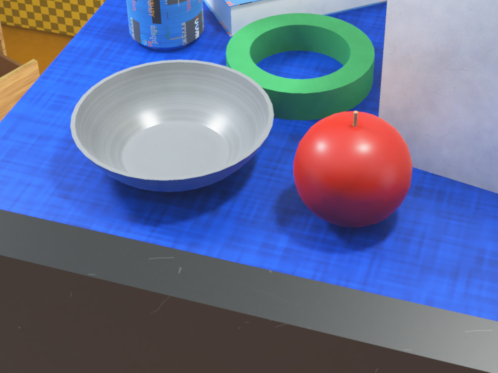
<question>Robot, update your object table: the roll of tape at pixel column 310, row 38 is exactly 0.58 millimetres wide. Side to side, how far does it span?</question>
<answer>That 0.58 millimetres doesn't fit this picture. I'd estimate 108 millimetres.</answer>
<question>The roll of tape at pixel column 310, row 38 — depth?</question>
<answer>~807 millimetres</answer>
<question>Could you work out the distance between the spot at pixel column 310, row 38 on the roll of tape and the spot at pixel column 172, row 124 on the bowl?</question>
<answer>~145 millimetres</answer>
